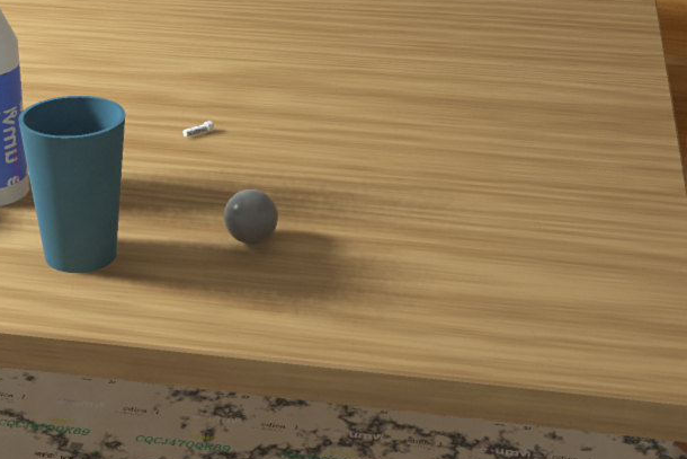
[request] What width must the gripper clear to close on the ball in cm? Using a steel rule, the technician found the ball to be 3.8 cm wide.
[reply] 3.8 cm
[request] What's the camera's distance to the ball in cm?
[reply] ~103.2 cm
